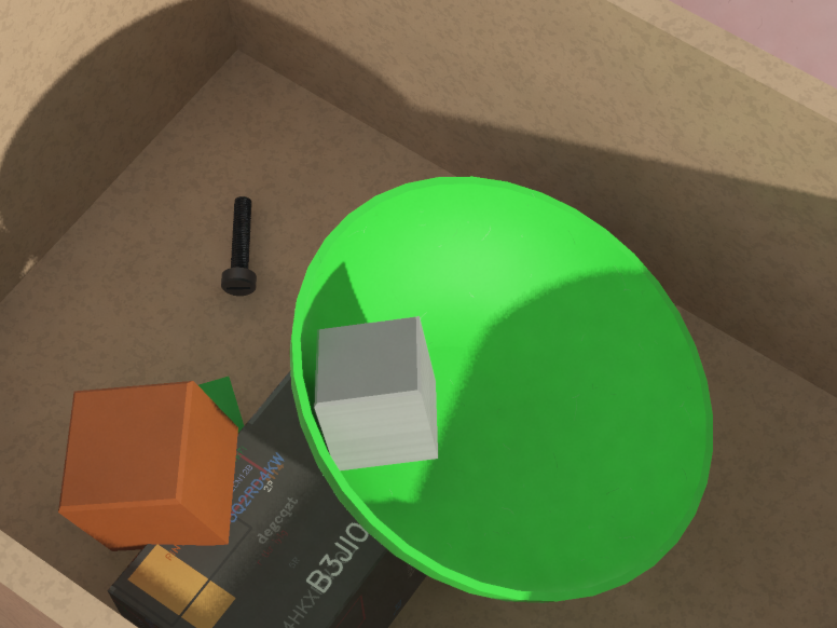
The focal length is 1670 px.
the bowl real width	157 mm
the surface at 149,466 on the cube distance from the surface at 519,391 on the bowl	142 mm
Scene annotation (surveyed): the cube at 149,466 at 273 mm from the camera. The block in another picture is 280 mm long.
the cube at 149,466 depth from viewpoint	273 mm
